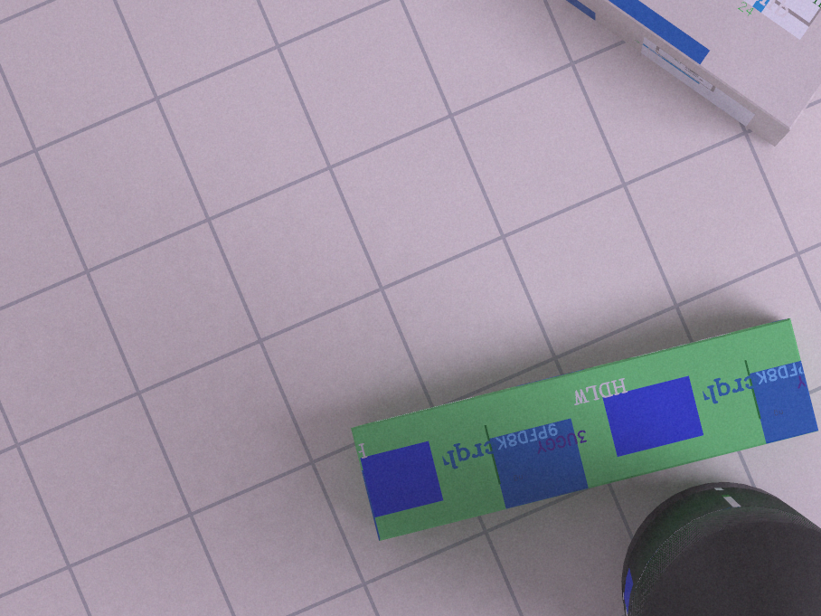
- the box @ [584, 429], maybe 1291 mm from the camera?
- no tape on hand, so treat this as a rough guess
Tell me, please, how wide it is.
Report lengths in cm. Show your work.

Distance: about 93.9 cm
Edge pixels: (570, 373), (598, 484)
Apparent size = sqrt((598 - 570)^2 + (484 - 373)^2) = 114 px
Focal length: about 2270 px
Real size = distance * apparent size / focal length = 93.9 * 114 / 2270 = 4.7 cm
